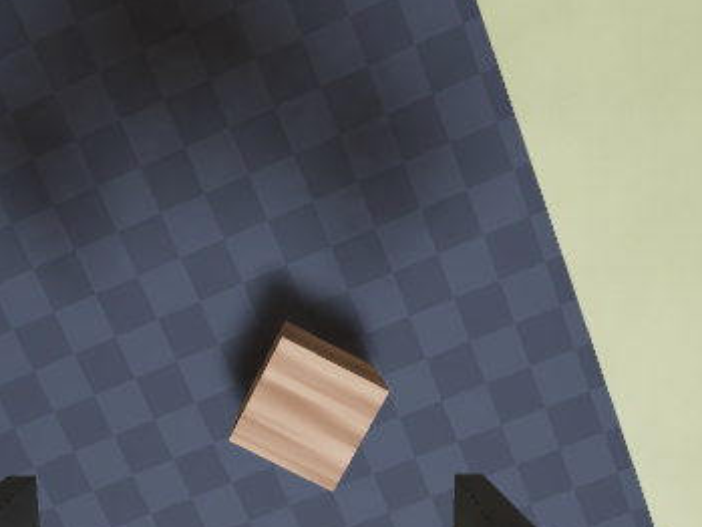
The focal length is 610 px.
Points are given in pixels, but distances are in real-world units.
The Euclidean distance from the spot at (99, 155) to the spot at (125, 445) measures 0.107 m.
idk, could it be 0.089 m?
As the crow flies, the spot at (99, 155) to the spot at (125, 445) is 0.107 m.
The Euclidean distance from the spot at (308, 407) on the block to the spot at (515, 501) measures 0.1 m.
